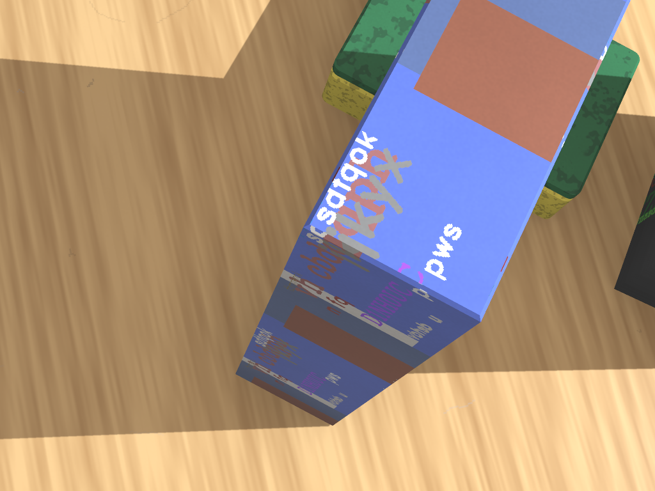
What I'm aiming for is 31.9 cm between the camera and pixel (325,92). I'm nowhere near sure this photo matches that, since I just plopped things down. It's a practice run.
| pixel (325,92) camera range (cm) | 37.9 |
